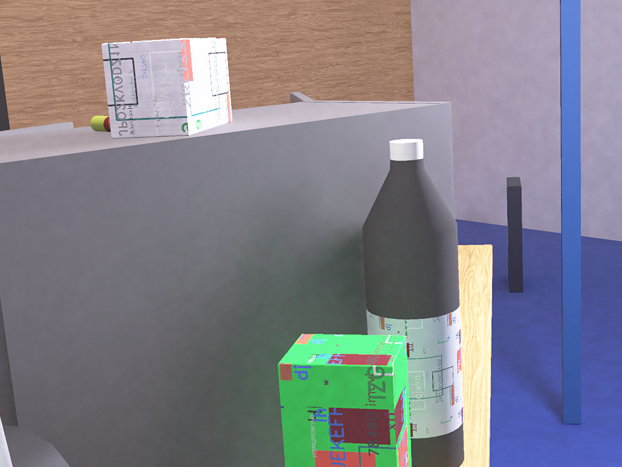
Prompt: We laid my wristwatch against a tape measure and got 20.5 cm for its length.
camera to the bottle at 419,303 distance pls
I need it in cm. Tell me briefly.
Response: Around 81.8 cm.

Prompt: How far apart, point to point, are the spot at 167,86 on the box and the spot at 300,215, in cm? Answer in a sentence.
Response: My estimate is 16.7 cm.

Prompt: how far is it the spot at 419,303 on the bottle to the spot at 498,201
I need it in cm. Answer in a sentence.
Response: They're about 424.5 cm apart.

